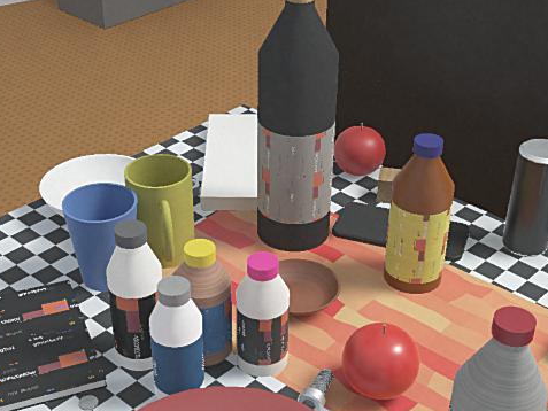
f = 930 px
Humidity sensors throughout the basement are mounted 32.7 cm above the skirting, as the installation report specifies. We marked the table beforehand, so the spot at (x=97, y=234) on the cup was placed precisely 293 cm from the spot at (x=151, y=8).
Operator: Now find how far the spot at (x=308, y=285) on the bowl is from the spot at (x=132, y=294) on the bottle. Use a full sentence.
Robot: The straight-line distance between the spot at (x=132, y=294) on the bottle and the spot at (x=308, y=285) on the bowl is 24 cm.
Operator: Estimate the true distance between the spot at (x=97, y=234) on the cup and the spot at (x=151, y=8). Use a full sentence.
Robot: A string stretched from the spot at (x=97, y=234) on the cup to the spot at (x=151, y=8) would measure 293 cm.
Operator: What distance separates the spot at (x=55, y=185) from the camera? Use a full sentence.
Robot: Measured from the camera, the spot at (x=55, y=185) is 117.3 cm away.
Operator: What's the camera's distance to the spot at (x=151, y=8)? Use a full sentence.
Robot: Along the camera's viewing axis, the spot at (x=151, y=8) is 377.2 cm out.
